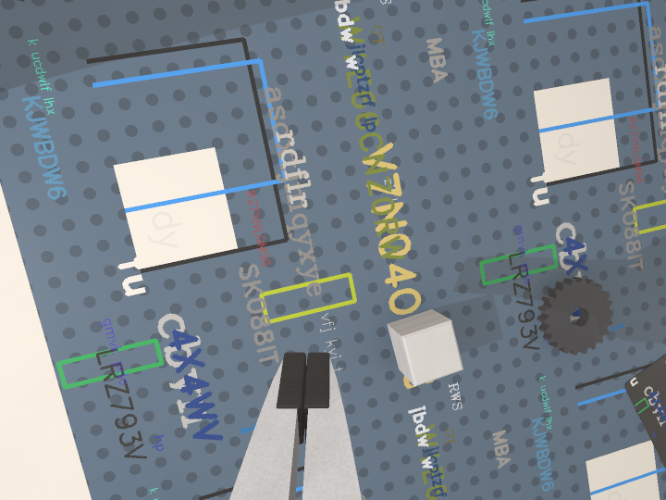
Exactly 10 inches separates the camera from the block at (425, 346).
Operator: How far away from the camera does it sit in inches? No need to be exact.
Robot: 10 inches
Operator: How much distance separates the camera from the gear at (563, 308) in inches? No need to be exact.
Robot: 12 inches
